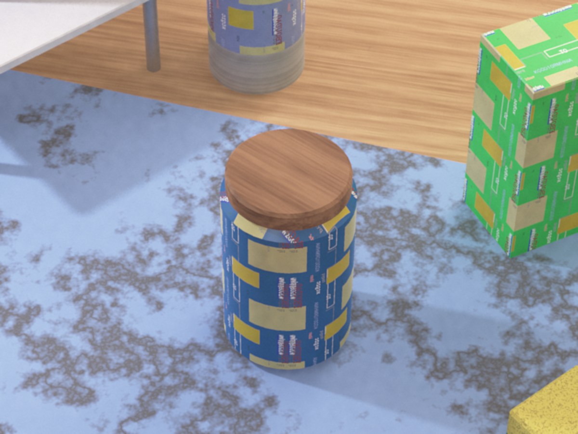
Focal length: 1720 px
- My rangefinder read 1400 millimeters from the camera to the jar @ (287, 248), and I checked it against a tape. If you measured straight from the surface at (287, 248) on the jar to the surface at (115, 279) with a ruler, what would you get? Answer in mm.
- about 254 millimeters
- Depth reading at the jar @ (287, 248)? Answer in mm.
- 1400 millimeters
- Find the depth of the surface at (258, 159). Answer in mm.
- about 1425 millimeters
